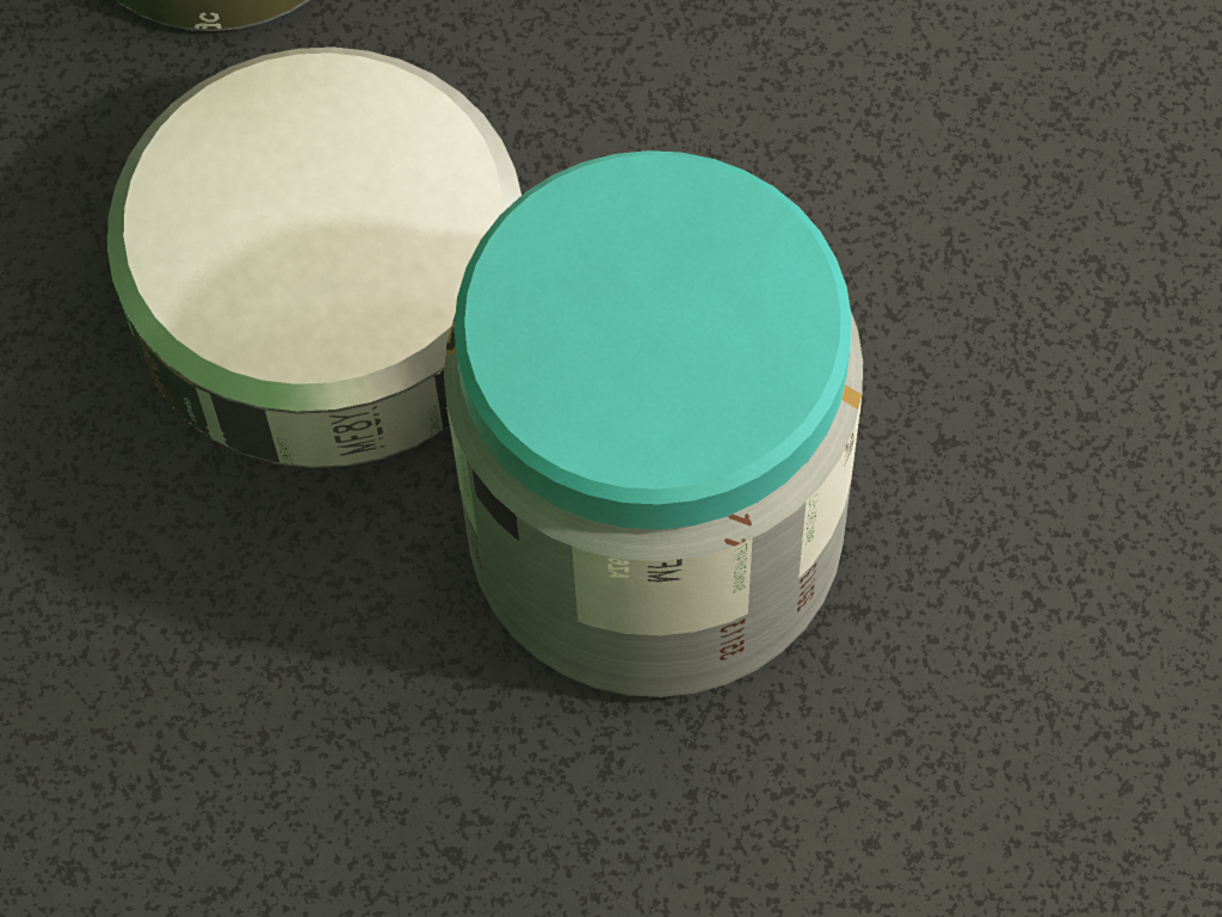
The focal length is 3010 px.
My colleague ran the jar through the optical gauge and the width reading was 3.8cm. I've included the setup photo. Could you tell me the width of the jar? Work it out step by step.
Real span ≈ 3.8 cm, as given
Answer: 3.8 cm
